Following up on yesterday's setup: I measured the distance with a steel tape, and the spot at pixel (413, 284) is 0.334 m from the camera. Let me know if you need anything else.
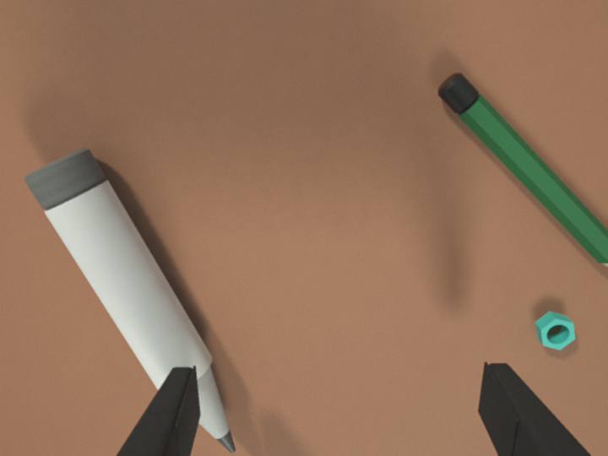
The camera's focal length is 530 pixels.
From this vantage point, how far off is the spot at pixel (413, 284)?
0.334 m
